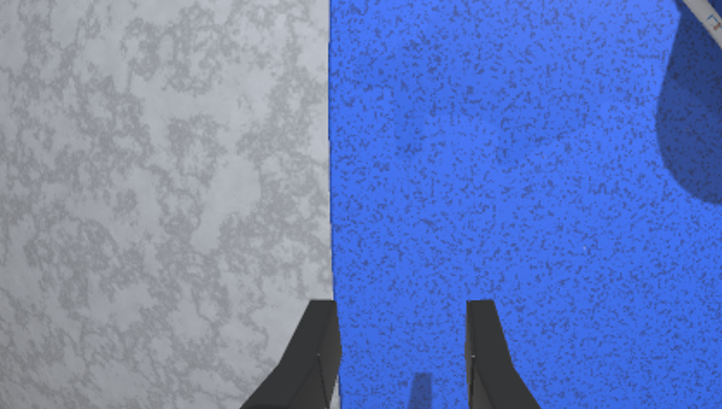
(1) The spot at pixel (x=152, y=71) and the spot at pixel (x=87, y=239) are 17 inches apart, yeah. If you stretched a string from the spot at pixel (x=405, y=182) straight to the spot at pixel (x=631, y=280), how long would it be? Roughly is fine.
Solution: Straight line: 5 inches.
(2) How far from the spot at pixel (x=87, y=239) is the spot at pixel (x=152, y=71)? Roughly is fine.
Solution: I'll go with the given 17 inches.
